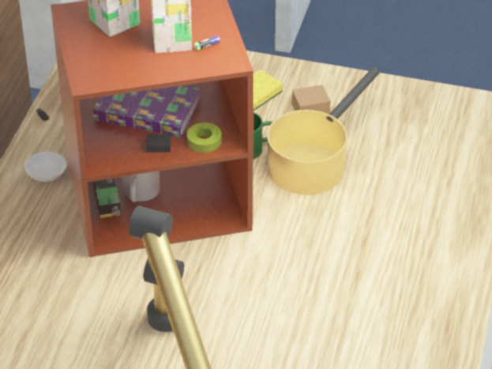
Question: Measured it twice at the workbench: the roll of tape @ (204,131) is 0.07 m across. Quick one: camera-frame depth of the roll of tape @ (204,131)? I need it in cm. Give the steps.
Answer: True size = 7.0 cm (from the question)
Edge pixels: (187, 137), (220, 137)
Size in pixels = 220 - 187 = 33 px
Focal length ≈ 1520 px
Distance = focal length * true size / size in pixels = 1520 * 7.0 / 33 = 322.4 cm
